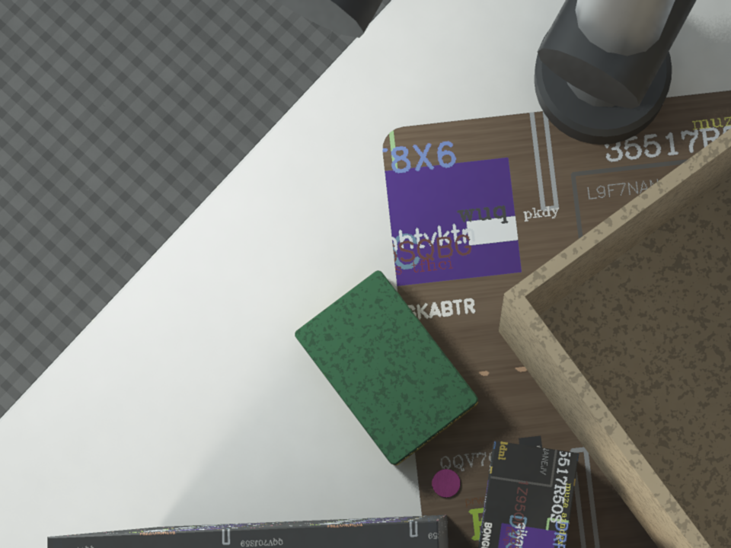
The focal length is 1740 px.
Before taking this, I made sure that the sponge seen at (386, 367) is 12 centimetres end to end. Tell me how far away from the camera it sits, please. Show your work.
Physical size = 12.0 cm (as stated)
Edge pixels: (335, 300), (437, 434)
Apparent size = √((437 − 335)² + (434 − 300)²) = 168 px
Distance = focal length × physical size / apparent size = 1740 × 12.0 / 168 = 124.3 cm
